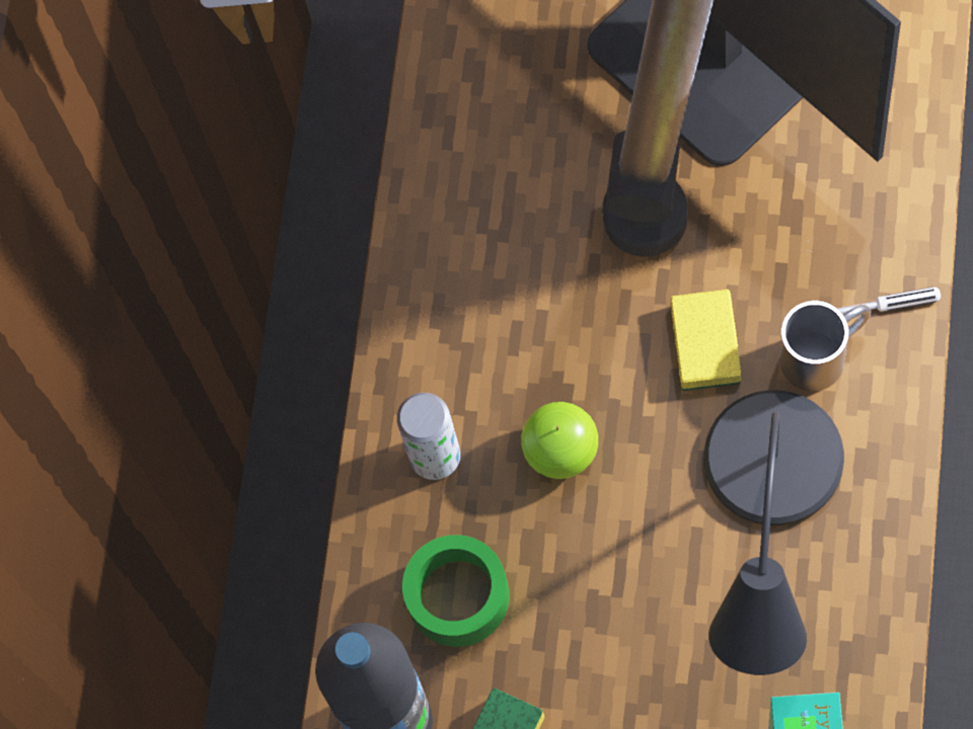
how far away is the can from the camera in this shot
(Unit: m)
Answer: That's 2.83 metres.
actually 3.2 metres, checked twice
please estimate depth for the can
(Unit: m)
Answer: Using the given value, 3.2 metres.
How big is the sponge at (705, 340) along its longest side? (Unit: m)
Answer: It's 0.12 metres long.
